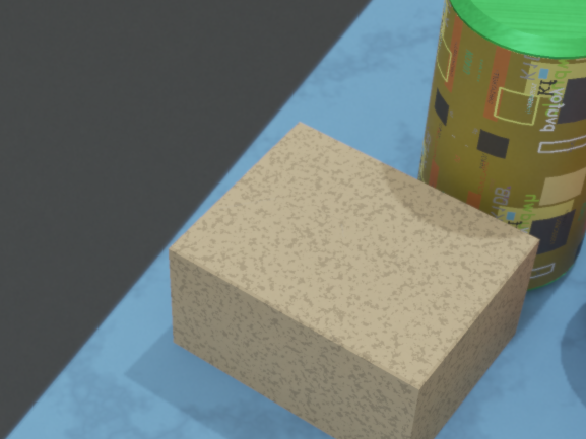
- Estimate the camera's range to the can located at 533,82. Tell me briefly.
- That's 43.9 cm.
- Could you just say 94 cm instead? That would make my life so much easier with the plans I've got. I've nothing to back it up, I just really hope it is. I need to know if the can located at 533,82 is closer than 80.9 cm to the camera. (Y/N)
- Y
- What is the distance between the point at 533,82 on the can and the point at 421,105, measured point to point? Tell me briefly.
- Somewhere around 15.2 cm.
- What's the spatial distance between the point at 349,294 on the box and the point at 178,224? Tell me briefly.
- My estimate is 114.3 cm.
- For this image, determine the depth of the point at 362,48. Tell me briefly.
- I'd estimate 61.4 cm.
